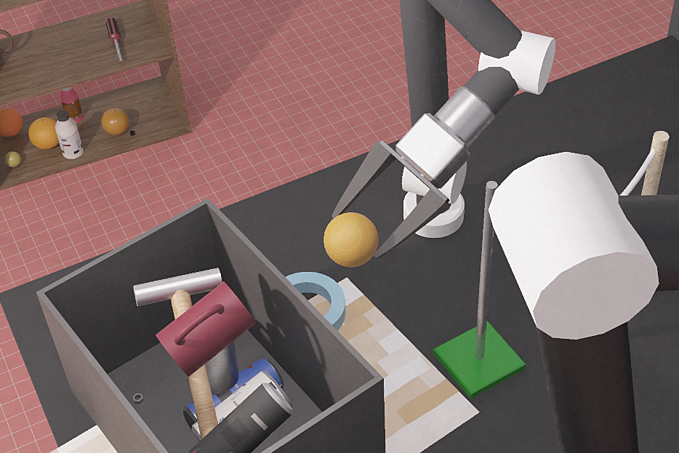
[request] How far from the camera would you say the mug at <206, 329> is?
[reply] 1.484 meters
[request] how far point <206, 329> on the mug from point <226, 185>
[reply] 1.541 meters
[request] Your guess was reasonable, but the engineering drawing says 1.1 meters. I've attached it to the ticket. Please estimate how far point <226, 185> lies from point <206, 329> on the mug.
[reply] 1.1 meters
